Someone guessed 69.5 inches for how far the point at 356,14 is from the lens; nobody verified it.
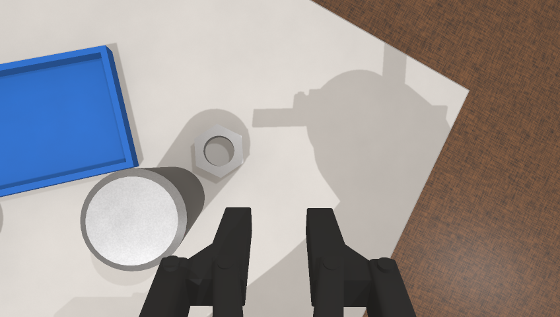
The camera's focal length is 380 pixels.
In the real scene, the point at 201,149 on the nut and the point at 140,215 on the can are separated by 4.8 inches, point to point.
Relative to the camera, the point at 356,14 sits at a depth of 47.1 inches.
